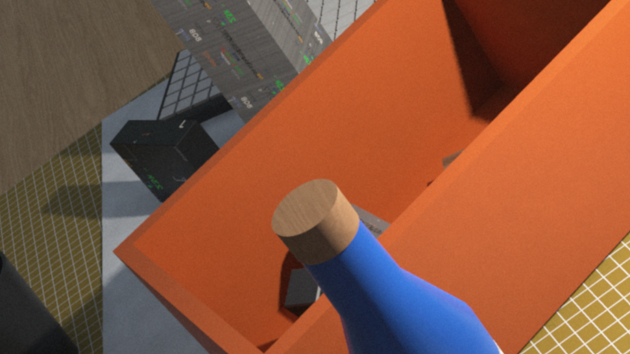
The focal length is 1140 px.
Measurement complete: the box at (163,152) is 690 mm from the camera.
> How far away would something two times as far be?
1380 mm.
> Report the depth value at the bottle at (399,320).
Around 350 mm.
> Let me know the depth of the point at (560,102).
Around 467 mm.
